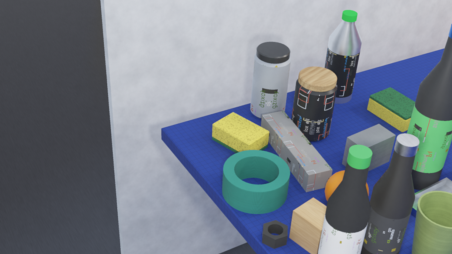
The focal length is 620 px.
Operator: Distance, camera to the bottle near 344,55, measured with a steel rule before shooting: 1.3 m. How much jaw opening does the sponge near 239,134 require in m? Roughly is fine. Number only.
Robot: 0.07
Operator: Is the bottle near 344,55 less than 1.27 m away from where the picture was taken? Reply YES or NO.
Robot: NO
